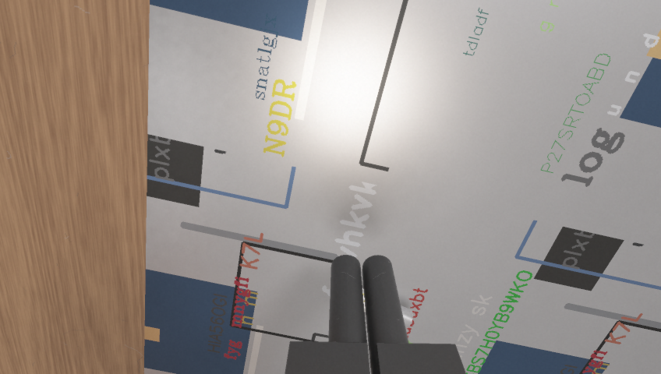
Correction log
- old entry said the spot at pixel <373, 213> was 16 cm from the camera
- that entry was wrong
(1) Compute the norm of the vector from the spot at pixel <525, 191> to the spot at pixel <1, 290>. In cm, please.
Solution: 28.5 cm
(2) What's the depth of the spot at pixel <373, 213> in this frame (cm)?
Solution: 16.8 cm
